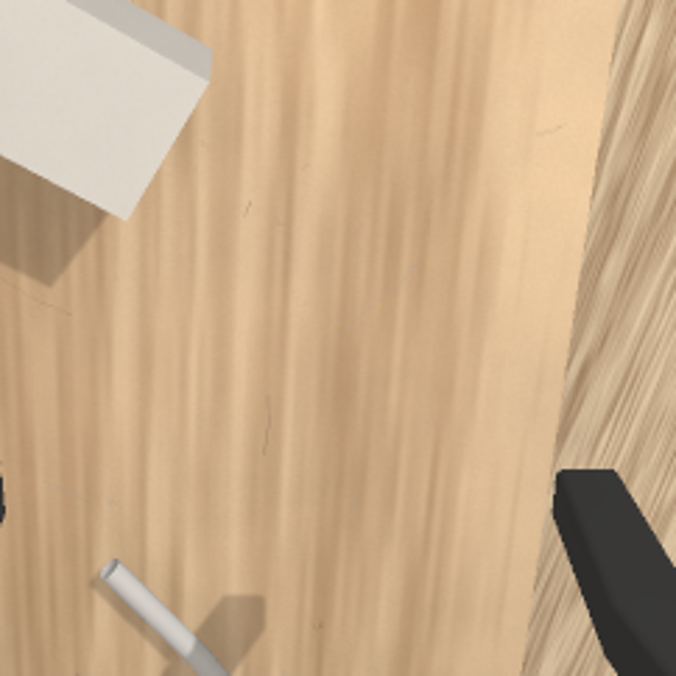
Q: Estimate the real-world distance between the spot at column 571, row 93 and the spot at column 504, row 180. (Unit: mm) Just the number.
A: 21
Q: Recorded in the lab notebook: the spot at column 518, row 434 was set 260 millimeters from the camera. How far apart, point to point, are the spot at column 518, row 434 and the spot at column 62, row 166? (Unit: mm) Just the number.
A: 120
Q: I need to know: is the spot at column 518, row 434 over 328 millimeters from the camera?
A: No.
